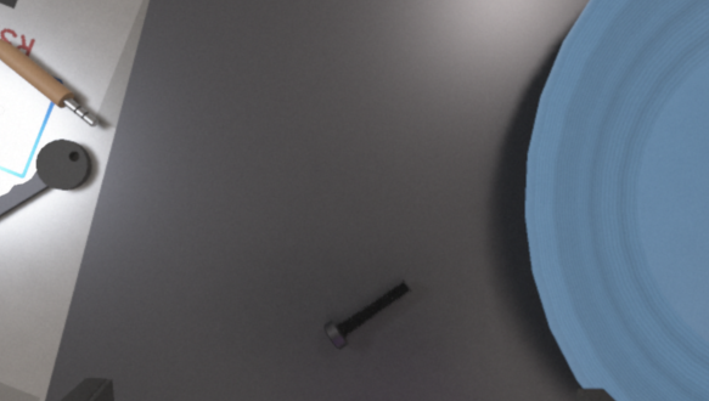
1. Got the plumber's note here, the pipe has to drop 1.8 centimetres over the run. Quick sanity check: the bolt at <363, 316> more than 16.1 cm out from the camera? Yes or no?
Yes
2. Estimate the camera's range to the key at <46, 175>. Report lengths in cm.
~21.3 cm
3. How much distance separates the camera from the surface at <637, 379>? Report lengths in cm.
~20 cm
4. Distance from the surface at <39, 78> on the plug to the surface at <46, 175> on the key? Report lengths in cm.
~3.5 cm
